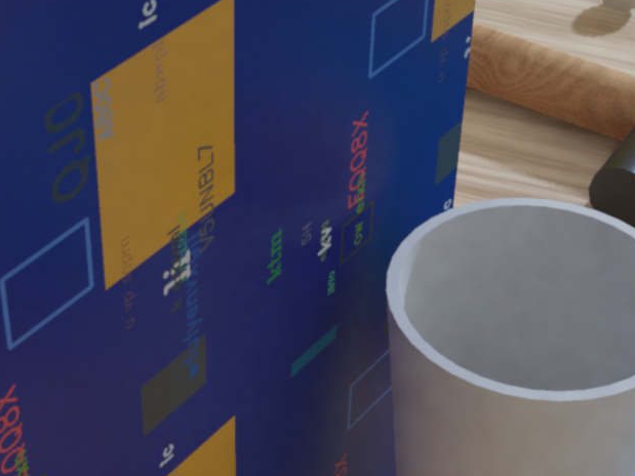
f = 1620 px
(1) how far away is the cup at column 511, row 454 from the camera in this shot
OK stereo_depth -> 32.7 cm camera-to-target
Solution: 32.7 cm
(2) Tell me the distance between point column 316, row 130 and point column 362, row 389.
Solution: 9.1 cm
